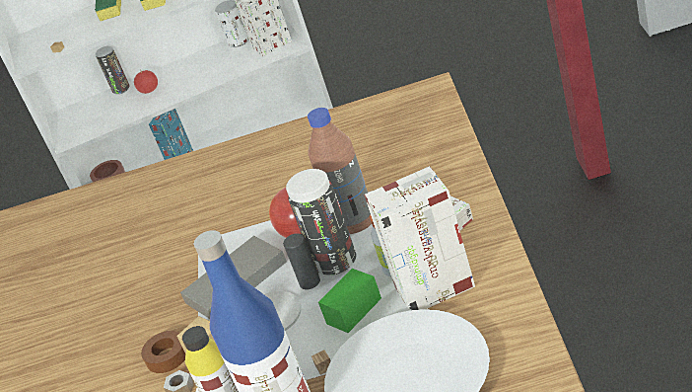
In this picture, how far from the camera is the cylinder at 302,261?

Around 5.1 ft

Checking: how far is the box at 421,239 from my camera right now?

Around 4.7 ft

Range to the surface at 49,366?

Around 5.3 ft

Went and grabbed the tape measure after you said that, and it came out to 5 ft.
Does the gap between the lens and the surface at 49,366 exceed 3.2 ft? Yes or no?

Yes

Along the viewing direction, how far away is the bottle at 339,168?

Around 4.9 ft

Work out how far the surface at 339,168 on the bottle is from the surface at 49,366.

Around 1.5 ft

